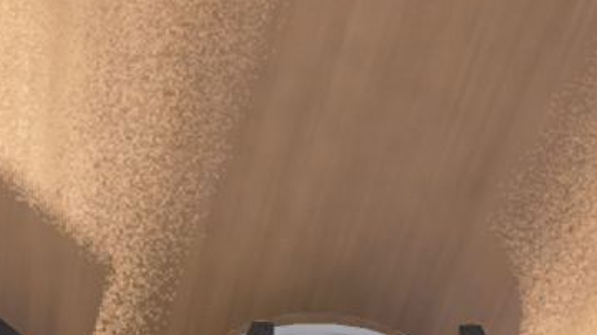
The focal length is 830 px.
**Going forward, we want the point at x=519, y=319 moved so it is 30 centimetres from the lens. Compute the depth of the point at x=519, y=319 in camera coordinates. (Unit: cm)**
25.6

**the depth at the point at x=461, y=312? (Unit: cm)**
25.5

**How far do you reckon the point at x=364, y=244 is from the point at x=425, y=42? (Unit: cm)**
6.4

